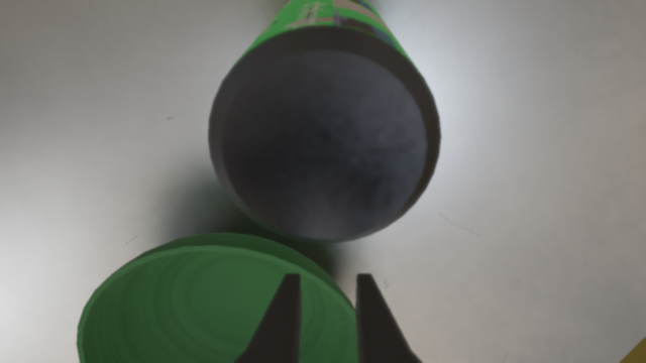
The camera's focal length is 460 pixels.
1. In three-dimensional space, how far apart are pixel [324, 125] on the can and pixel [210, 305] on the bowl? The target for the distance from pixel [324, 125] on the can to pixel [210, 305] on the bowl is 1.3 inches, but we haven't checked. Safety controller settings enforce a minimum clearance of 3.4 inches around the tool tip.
around 8.8 inches
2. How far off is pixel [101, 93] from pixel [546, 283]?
around 10.9 inches
